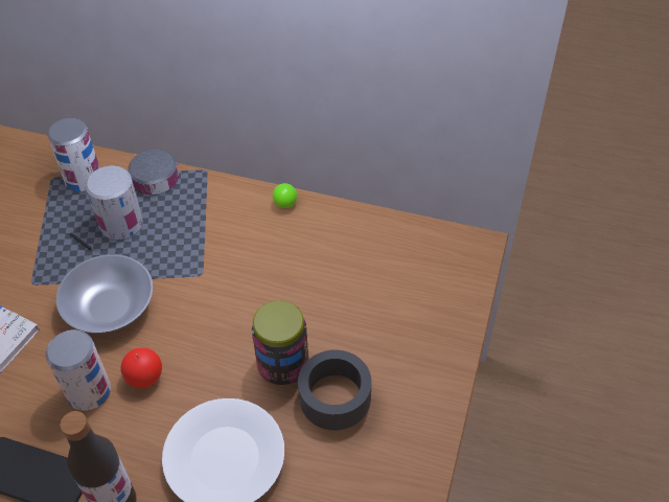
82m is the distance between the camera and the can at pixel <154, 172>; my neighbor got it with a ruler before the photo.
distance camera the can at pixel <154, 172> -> 82m can't be right. It looks like about 1.55m.
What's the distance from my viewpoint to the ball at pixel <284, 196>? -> ~1.51m
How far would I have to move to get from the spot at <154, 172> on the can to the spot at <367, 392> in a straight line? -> ~0.57m
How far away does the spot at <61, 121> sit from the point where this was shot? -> ~1.51m
